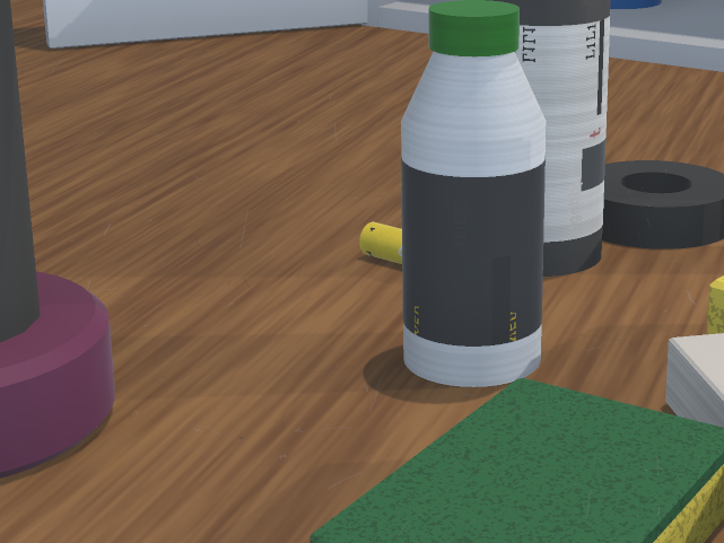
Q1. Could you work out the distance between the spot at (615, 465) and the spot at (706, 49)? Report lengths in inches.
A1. 24

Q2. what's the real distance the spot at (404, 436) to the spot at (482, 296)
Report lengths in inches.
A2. 2

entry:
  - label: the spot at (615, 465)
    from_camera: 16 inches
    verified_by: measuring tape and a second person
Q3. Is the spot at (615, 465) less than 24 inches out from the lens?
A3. yes

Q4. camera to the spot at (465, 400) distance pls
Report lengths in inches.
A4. 20

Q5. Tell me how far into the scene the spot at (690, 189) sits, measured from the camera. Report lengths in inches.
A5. 26

